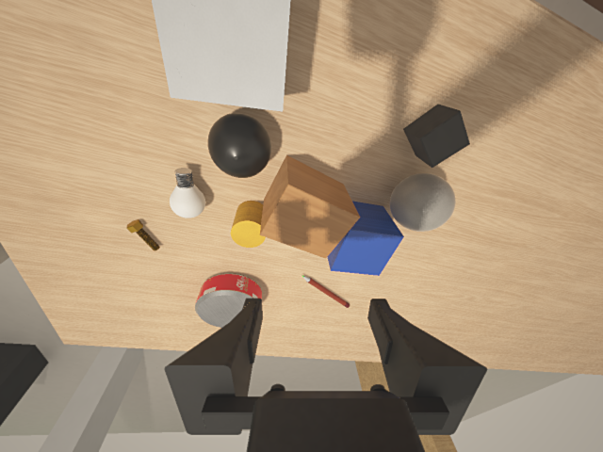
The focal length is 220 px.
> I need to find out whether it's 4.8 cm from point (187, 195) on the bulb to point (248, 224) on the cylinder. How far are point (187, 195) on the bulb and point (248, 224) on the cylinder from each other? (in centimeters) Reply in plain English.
Looks like 6 cm.
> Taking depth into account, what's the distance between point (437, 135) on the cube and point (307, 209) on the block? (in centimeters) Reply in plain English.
It's about 11.9 cm.
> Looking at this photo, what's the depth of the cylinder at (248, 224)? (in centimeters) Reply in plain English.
Its depth is about 20.9 cm.
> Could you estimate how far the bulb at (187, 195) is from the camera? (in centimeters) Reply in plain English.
It's roughly 20 cm from the lens.
